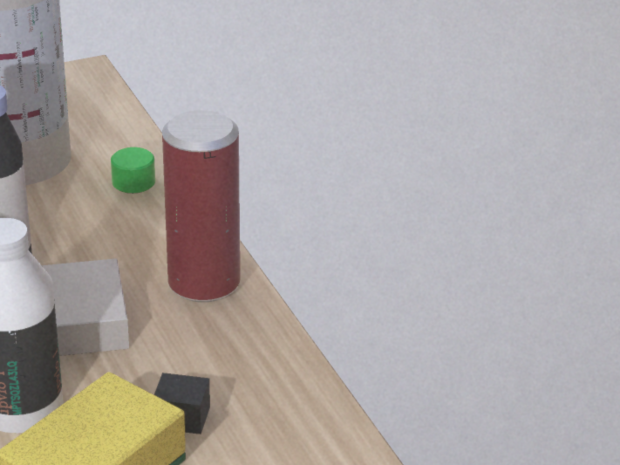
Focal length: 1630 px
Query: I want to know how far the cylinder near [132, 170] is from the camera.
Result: Along the camera's viewing axis, the cylinder near [132, 170] is 128.9 centimeters out.
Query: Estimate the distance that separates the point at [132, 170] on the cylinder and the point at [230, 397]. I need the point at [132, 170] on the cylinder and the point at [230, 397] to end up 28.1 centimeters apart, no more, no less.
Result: The direct distance between the point at [132, 170] on the cylinder and the point at [230, 397] works out to 26.8 centimeters.
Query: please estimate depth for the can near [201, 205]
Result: The camera sees the can near [201, 205] at a depth of 113 centimeters.
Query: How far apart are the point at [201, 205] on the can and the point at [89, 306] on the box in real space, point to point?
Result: The vector from the point at [201, 205] on the can to the point at [89, 306] on the box has a length of 10.5 centimeters.
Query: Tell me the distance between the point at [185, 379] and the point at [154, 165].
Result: A straight line from the point at [185, 379] to the point at [154, 165] would be 28.6 centimeters long.
